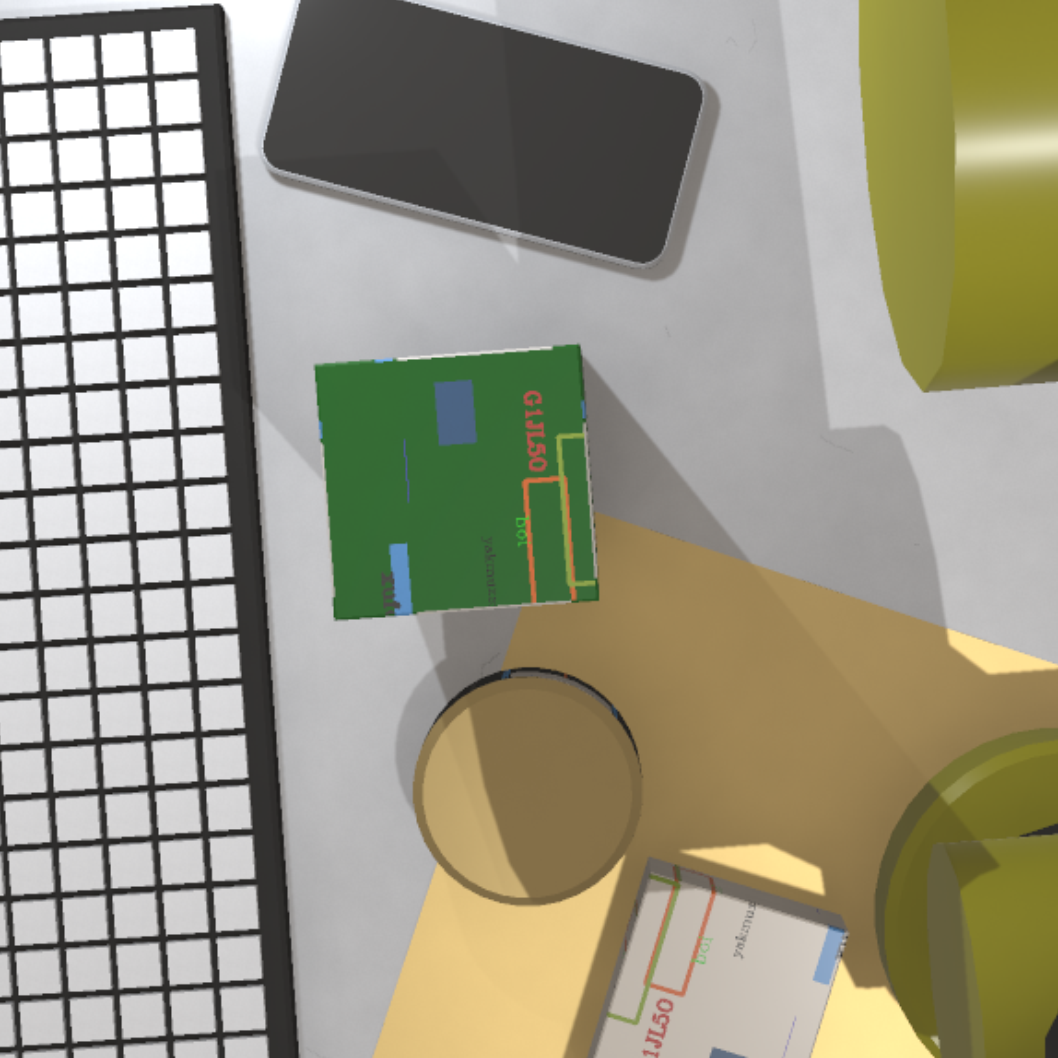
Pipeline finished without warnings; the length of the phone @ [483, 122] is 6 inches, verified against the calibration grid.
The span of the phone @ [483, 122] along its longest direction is 6 inches.
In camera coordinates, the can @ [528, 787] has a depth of 29 inches.
